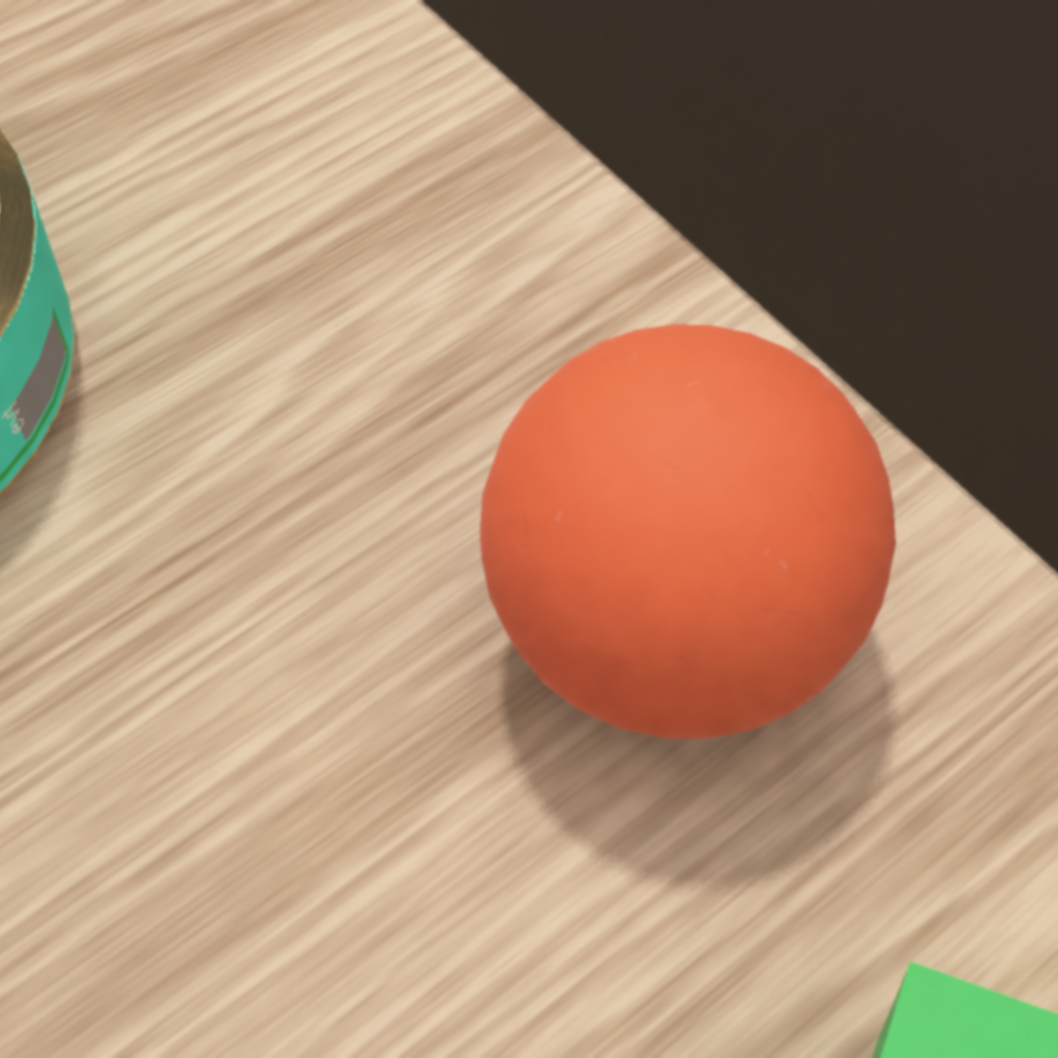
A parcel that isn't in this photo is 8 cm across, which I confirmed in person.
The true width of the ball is 5 cm.
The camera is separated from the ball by 24 cm.
